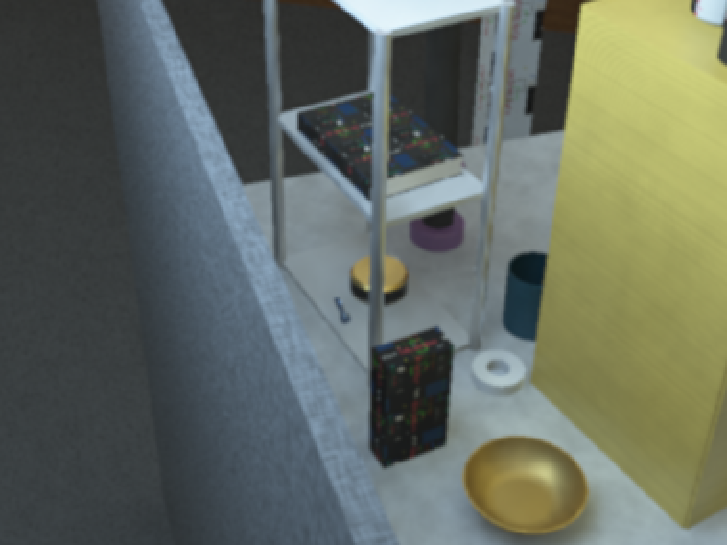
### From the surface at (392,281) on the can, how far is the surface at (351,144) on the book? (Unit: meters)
It comes to 0.26 m.

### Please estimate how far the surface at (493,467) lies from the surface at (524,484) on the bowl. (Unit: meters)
approx 0.04 m

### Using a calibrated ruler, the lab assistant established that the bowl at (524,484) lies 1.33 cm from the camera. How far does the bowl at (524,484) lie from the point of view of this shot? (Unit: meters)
Roughly 1.33 m. The 1.33 cm figure must have the wrong number or unit.

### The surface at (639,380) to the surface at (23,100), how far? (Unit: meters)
Looks like 2.79 m.

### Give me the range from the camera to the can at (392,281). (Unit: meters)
The camera is 1.57 m from the can at (392,281).

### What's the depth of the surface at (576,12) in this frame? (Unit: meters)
3.96 m or so.

